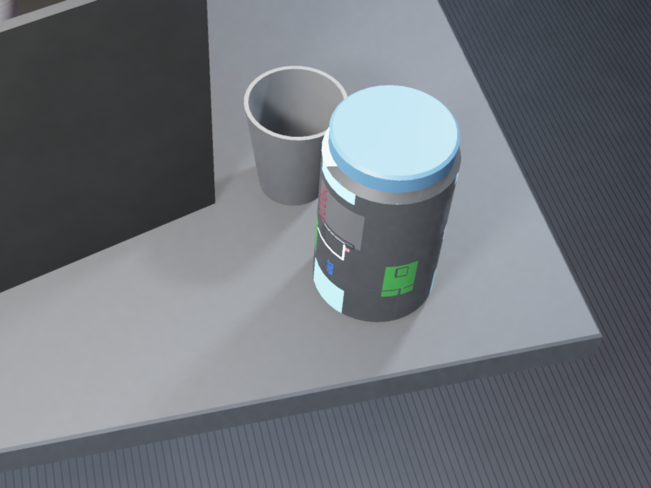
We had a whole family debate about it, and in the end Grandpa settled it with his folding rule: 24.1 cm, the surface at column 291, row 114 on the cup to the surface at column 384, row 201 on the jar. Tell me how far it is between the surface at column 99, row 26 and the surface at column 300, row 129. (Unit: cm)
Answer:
28.7
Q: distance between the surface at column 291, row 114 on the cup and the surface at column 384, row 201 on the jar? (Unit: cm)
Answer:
24.1
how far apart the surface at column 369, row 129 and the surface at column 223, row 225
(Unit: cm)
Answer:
23.1
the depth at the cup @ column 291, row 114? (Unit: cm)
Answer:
100.6
